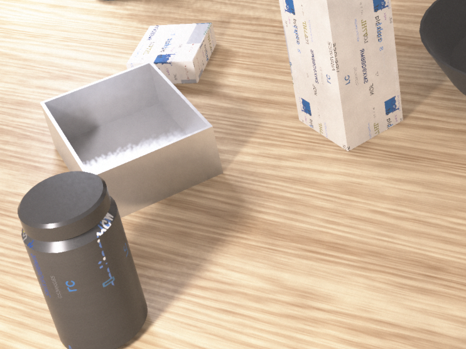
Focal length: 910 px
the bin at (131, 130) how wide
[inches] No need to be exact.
about 5 inches
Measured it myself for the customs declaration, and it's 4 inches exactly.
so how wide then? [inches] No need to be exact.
4 inches
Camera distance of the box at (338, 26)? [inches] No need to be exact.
about 24 inches
